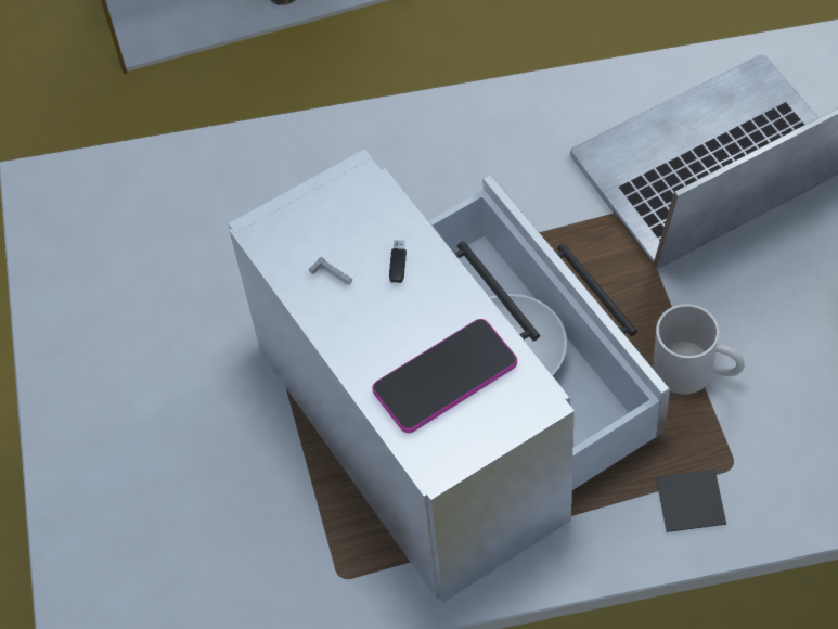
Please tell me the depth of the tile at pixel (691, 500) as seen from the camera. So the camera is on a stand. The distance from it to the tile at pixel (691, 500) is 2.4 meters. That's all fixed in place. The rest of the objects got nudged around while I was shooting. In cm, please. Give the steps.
Depth ≈ 240.0 cm, as given
There's nothing to calculate: the depth is 240.0 cm.
